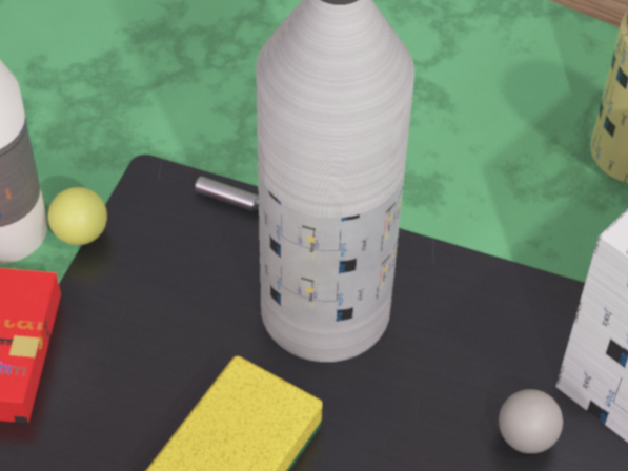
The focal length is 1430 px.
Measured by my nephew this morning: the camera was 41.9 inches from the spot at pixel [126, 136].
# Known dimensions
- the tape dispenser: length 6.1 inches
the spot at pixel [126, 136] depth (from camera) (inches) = 41.9
